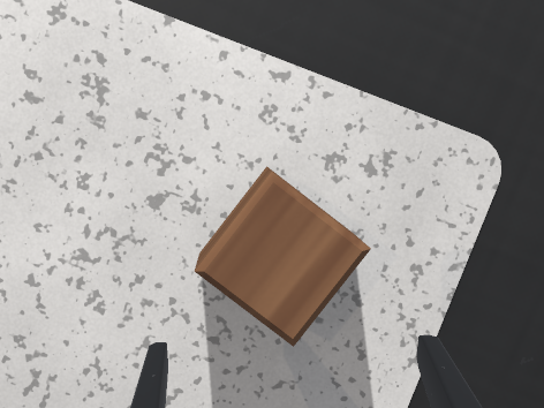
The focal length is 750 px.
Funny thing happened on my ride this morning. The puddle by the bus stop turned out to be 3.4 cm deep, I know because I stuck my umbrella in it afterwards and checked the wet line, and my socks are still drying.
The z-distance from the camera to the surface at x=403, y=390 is 18.4 cm.
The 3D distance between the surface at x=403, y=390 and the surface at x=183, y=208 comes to 6.9 cm.
